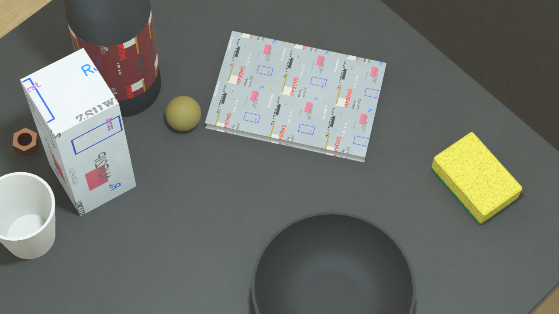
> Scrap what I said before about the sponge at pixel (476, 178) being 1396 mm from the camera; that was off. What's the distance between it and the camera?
Relative to the camera, the sponge at pixel (476, 178) sits at a depth of 1331 mm.
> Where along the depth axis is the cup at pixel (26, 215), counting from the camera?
The distance between the lens and the cup at pixel (26, 215) is 1333 mm.
